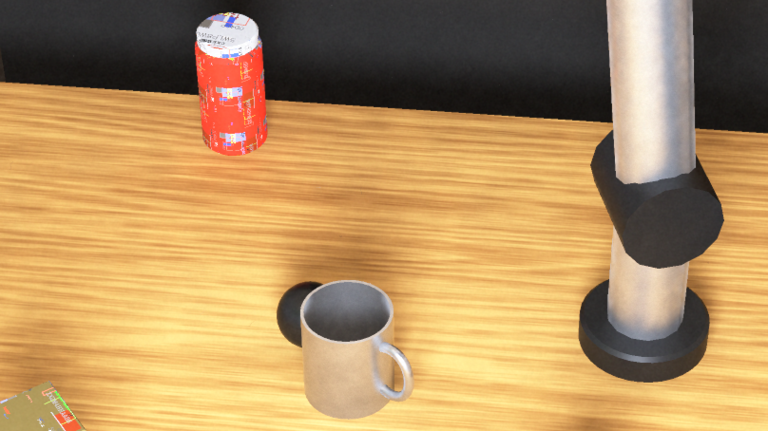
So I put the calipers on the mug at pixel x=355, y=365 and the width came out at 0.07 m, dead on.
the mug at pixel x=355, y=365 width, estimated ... 0.07 m.
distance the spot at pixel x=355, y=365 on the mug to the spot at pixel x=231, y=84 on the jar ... 0.33 m.
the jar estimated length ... 0.12 m.
